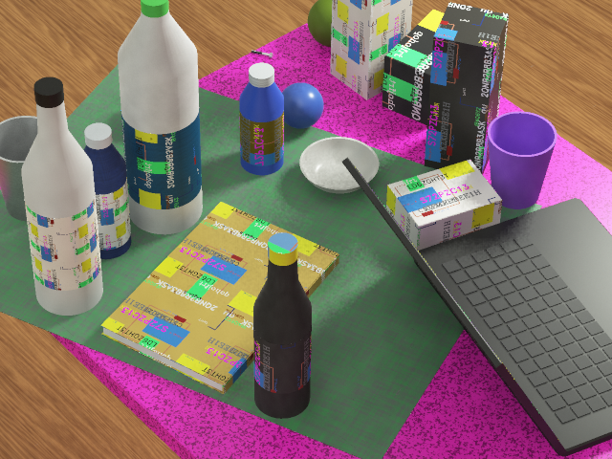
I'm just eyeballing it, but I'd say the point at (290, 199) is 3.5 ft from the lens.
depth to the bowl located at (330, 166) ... 7.7 ft
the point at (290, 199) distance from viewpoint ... 7.6 ft
